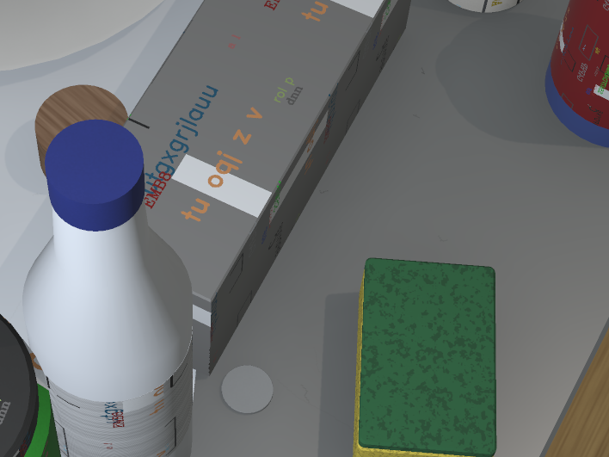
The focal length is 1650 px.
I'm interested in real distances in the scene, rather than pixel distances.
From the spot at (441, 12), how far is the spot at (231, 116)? Roughly 6.7 in
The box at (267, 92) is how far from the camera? Roughly 27.5 in
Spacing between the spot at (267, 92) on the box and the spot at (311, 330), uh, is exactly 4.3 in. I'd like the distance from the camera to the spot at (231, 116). Roughly 27.4 in
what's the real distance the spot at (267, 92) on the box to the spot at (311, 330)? 4.3 in
